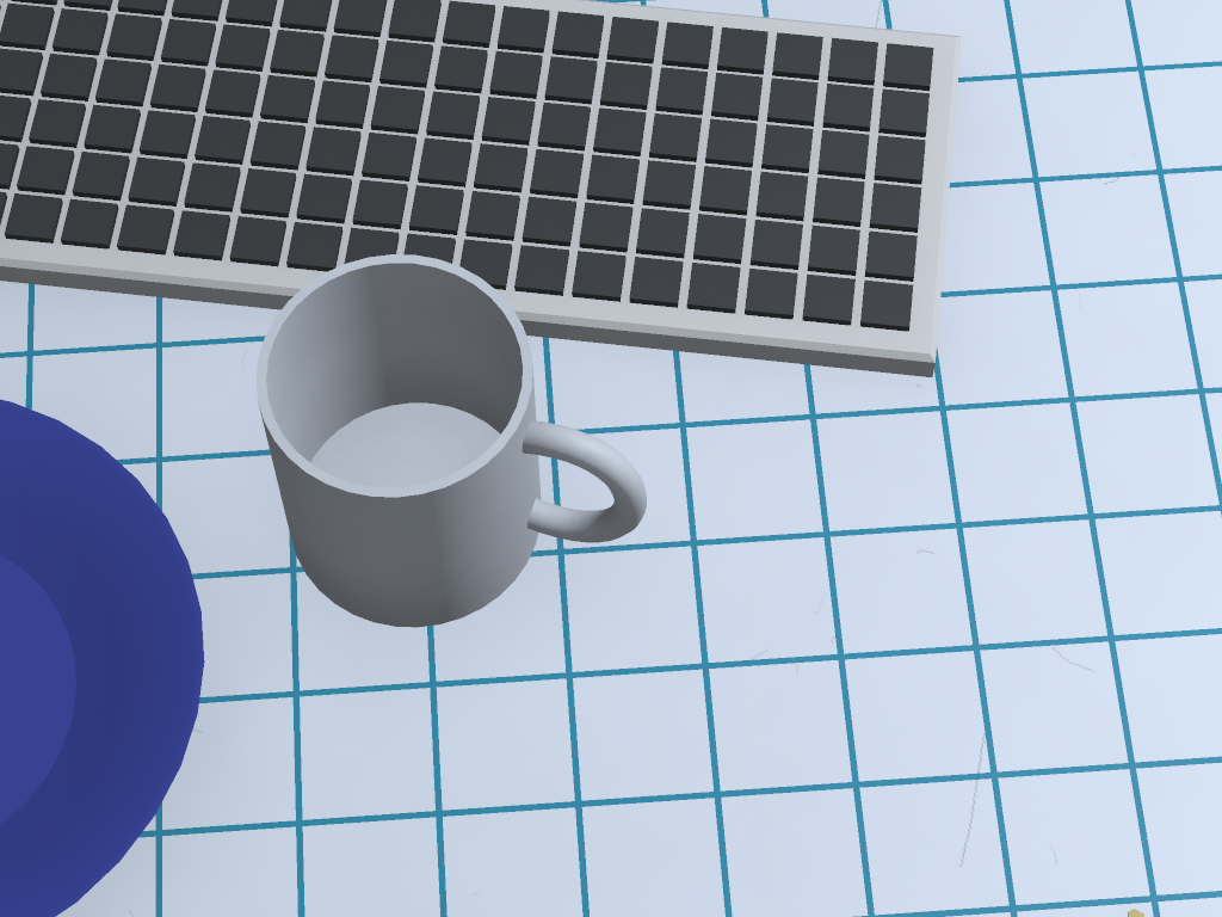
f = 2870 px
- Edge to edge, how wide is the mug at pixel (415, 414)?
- 88 millimetres
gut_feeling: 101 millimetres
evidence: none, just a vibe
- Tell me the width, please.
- 88 millimetres
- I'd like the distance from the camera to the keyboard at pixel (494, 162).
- 965 millimetres
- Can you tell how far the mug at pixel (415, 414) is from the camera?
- 936 millimetres
